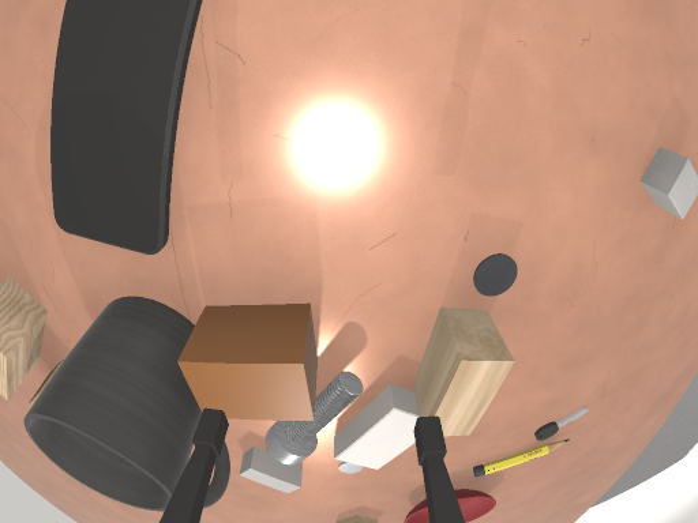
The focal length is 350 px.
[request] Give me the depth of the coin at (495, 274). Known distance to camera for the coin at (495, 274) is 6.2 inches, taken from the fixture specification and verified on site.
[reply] 6.2 inches
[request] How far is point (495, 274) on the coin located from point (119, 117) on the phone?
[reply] About 7.2 inches
